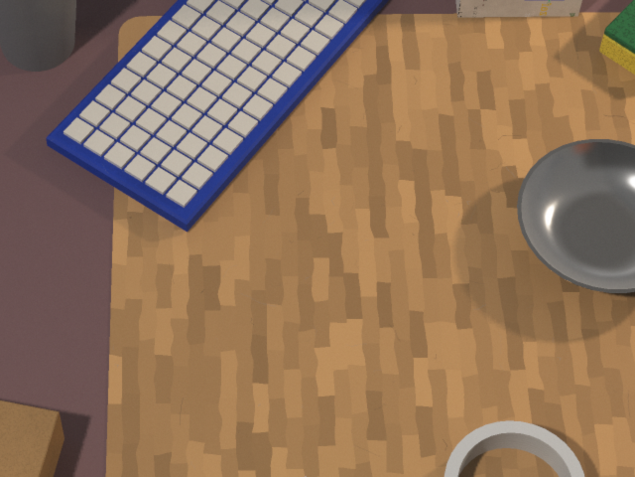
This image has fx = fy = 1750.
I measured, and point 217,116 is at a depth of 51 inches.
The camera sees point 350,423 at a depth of 47 inches.
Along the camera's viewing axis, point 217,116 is 51 inches out.
